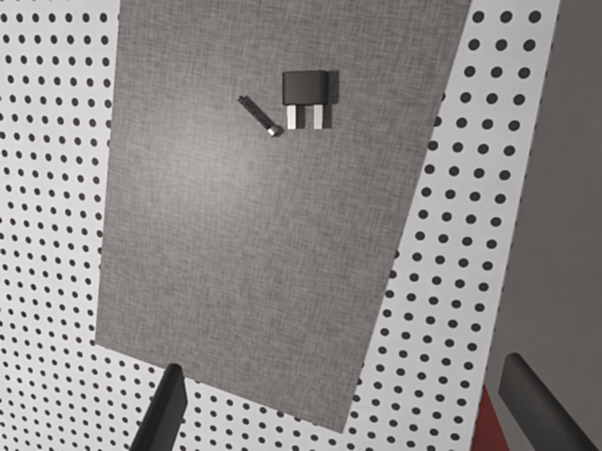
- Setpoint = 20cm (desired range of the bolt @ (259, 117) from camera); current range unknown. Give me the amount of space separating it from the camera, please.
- 31.5cm
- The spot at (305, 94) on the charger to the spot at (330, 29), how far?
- 5.5cm
